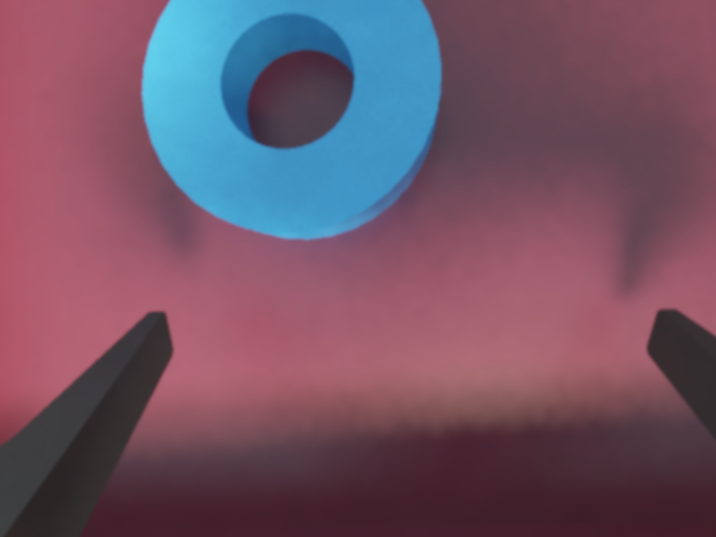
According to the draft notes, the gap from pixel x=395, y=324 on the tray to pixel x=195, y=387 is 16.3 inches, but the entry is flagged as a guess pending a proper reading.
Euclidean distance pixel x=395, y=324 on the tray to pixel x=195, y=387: 2.3 inches
